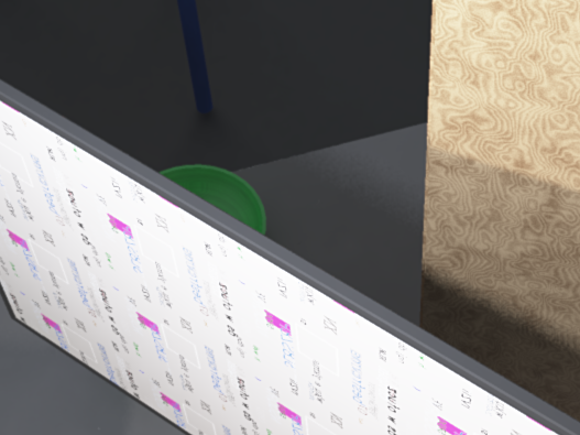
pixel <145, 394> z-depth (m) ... 1.02
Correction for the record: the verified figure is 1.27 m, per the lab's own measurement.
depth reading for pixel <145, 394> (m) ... 1.27
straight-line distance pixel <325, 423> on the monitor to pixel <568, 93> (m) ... 0.32
